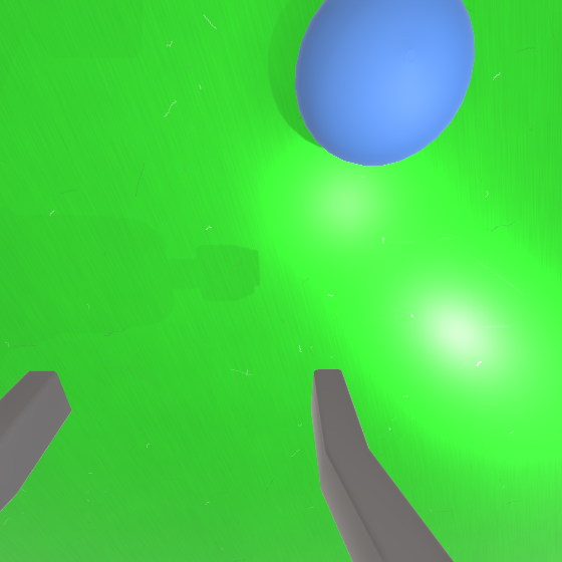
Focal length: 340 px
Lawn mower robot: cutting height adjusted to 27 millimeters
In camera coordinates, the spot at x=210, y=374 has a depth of 225 millimeters.
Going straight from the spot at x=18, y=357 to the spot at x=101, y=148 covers 146 millimeters.
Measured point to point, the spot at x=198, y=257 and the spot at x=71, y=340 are 99 millimeters apart.
